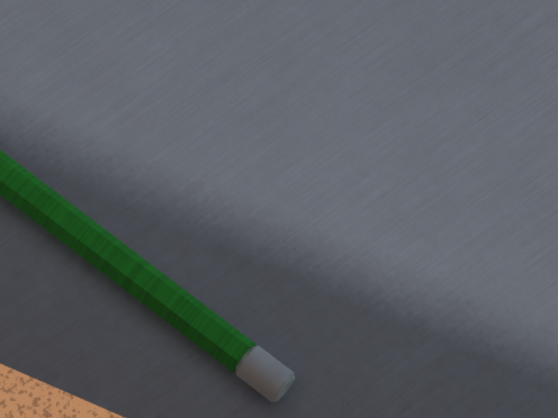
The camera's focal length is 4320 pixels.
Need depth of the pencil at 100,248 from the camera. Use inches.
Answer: 45.7 inches.
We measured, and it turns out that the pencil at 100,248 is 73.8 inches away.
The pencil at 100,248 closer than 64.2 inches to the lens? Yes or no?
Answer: No.
